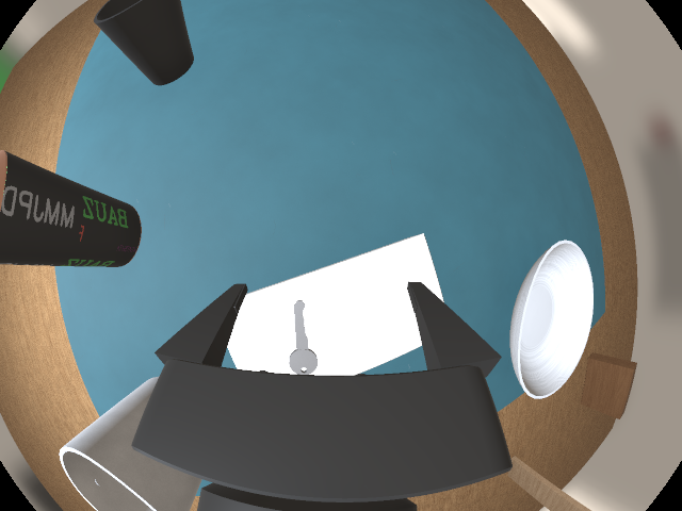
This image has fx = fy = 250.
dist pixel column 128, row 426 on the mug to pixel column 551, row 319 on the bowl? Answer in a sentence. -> A string stretched from pixel column 128, row 426 on the mug to pixel column 551, row 319 on the bowl would measure 39.2 cm.
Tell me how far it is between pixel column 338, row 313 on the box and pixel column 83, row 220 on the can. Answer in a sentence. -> A straight line from pixel column 338, row 313 on the box to pixel column 83, row 220 on the can would be 16.9 cm long.
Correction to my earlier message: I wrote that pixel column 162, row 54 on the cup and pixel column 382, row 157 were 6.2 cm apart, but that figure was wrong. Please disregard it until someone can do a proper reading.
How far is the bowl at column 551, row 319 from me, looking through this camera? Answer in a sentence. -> The camera sees the bowl at column 551, row 319 at a depth of 21 cm.
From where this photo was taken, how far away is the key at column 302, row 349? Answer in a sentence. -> Seen from the camera, the key at column 302, row 349 lies at a depth of 14.4 cm.
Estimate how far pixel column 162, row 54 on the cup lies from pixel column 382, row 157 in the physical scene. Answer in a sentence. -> The vector from pixel column 162, row 54 on the cup to pixel column 382, row 157 has a length of 21.5 cm.
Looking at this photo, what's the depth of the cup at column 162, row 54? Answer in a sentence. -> The cup at column 162, row 54 has a depth from the camera of 12 cm.
